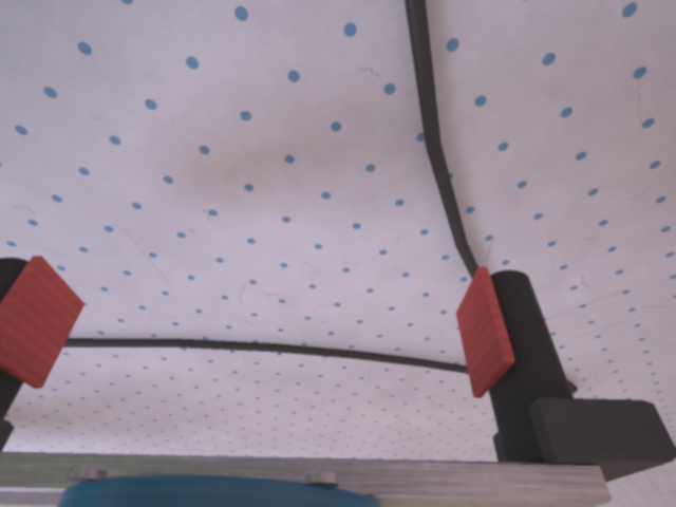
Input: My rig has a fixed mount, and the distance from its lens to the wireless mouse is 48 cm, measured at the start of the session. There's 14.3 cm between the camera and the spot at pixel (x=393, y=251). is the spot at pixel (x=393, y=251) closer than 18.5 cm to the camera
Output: yes
